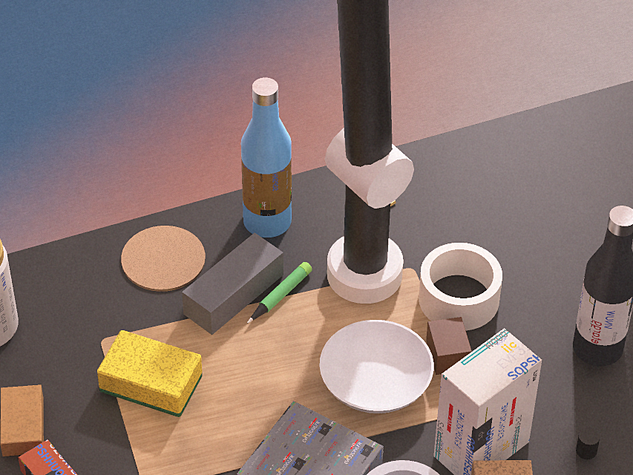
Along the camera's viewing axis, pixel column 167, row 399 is 2.18 meters out.
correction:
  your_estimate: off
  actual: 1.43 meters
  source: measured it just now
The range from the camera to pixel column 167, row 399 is 1.43 meters.
